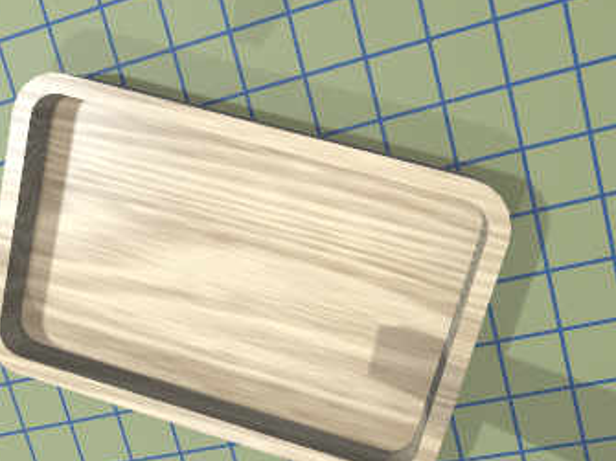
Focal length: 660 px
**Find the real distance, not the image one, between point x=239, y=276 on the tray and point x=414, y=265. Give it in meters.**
About 0.047 m apart.

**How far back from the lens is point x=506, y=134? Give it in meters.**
0.168 m.

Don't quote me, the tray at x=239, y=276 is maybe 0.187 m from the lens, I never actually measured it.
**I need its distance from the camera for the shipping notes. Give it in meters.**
Somewhere near 0.18 m.

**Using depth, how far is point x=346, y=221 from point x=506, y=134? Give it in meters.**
About 0.045 m, straight-line.

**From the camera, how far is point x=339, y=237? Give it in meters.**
0.175 m, roughly.

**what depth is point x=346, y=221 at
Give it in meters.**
Maybe 0.174 m.

